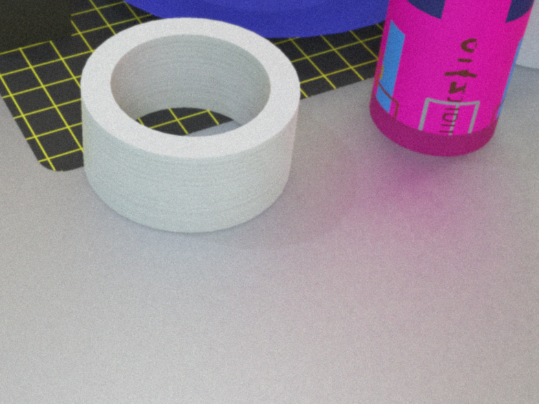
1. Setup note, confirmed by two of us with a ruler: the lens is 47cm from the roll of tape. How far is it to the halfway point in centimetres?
23.5 centimeters.
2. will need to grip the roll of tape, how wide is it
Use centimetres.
9.6 centimeters.
